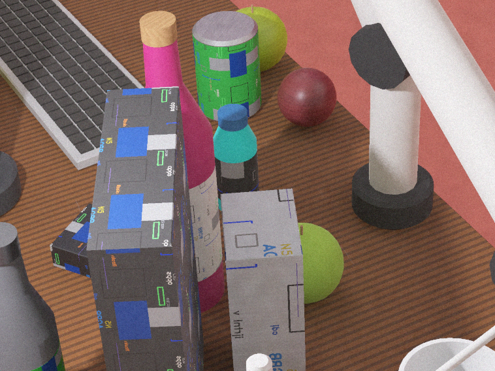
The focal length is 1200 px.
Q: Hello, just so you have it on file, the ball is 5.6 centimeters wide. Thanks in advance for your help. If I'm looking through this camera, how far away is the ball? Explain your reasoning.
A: Physical size ≈ 5.6 cm (from the question)
Endpoints: (277, 96), (335, 96)
Size in the image = 335 - 277 = 58 px
Distance = focal length × physical size / size in the image = 1200 × 5.6 / 58 = 115.9 cm
